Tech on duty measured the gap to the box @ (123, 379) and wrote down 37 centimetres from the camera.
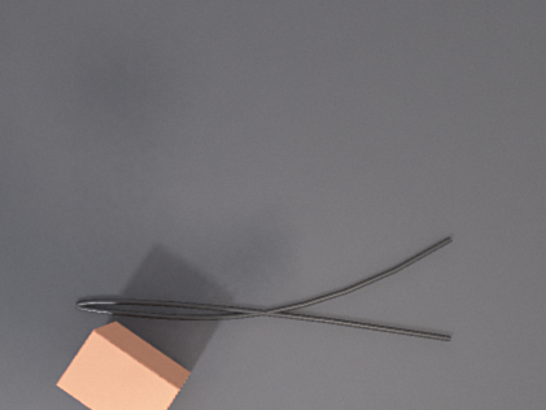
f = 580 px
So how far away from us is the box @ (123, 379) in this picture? 37 centimetres
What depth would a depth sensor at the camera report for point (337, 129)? approx. 45 centimetres
